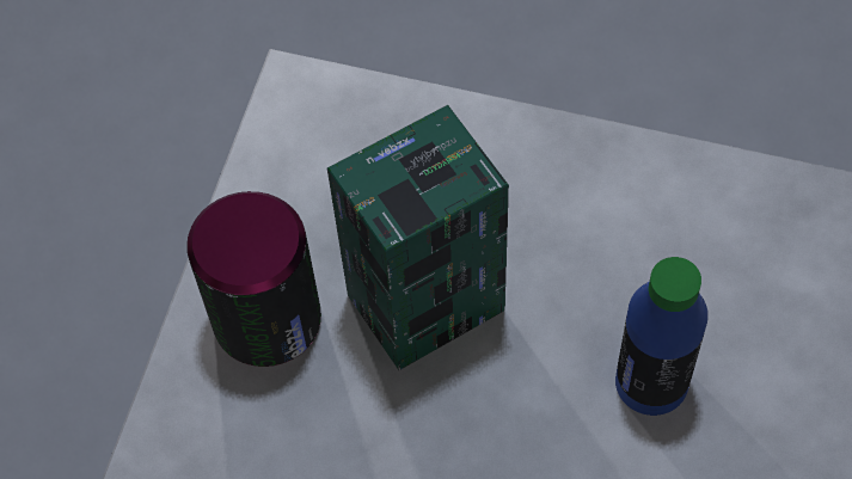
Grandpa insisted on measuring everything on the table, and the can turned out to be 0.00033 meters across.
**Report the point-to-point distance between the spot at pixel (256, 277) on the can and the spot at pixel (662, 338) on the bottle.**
0.25 meters

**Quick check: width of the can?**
About 0.071 meters, going by the photo. Is 0.00033 meters a typo?

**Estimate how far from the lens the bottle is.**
0.932 meters

